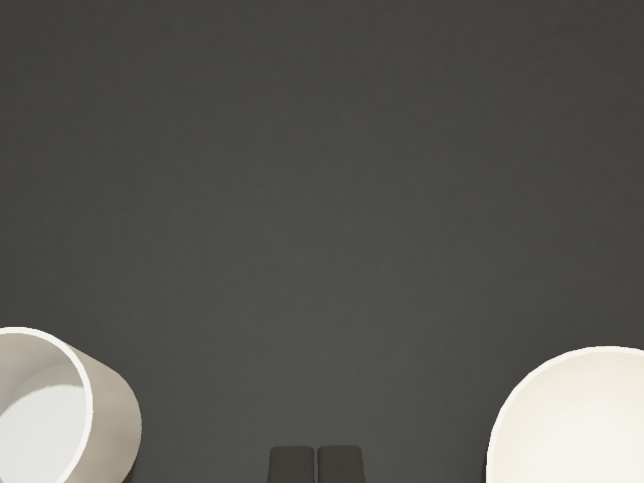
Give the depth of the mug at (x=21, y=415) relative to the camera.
0.377 m.
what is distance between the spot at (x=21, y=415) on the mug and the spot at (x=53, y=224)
The distance is about 0.125 m.
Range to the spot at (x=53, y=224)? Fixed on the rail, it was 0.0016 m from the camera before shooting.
That 0.0016 m doesn't fit this picture. I'd estimate 0.426 m.
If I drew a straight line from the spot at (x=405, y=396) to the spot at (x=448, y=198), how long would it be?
Straight line: 0.134 m.
